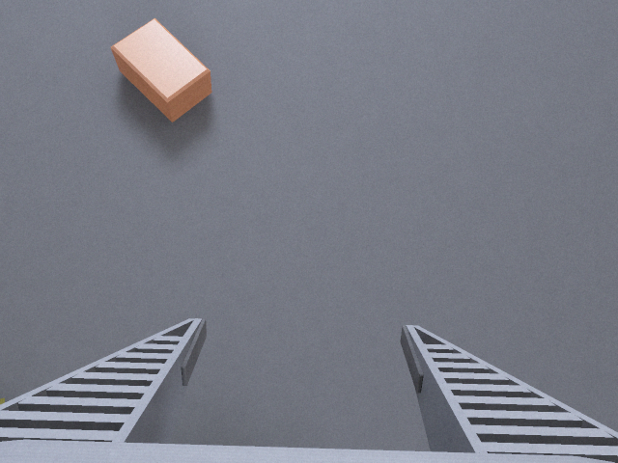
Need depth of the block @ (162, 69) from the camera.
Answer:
251 mm
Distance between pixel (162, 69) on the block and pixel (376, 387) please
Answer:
219 mm
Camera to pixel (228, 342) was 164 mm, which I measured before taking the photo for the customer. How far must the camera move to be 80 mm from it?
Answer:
84 mm
